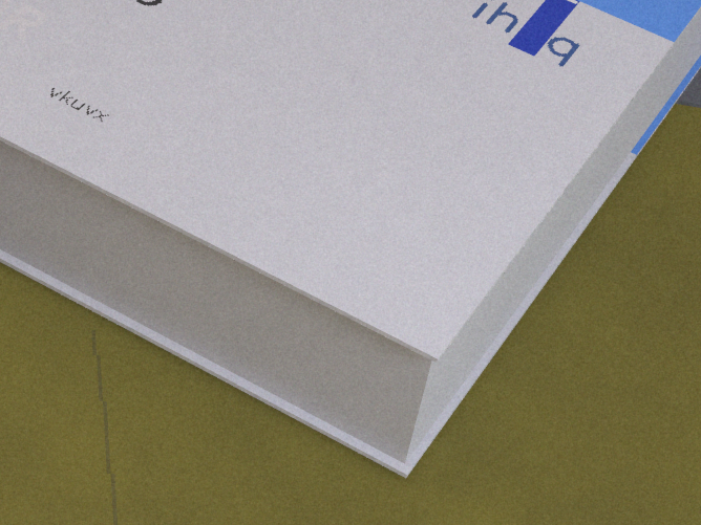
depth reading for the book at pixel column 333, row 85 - 39.5 centimeters
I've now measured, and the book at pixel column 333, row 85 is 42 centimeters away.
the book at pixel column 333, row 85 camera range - 42 centimeters
